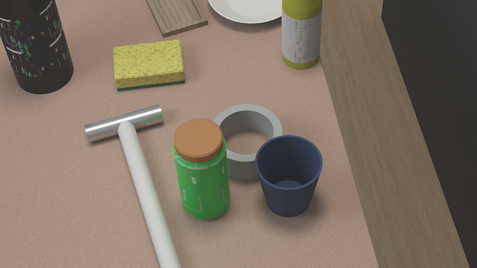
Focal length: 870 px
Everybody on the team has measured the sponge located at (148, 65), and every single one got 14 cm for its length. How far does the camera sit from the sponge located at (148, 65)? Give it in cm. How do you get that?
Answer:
Real span = 14.0 cm (as stated)
Edges: (114, 69), (182, 61)
Span in the image = √((182 − 114)² + (69 − 61)²) = 68 px
Depth = focal length × real span ÷ span in the image = 870 × 14.0 ÷ 68 = 179.1 cm
